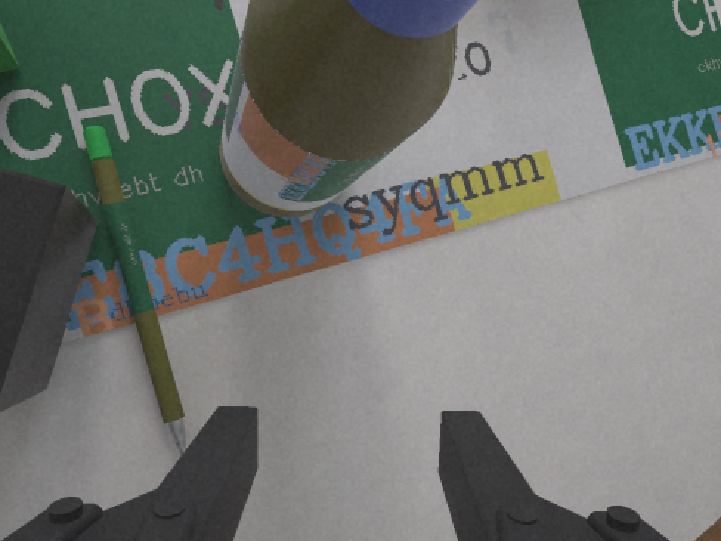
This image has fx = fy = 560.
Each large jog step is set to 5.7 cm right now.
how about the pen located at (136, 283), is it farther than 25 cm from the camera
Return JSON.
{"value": false}
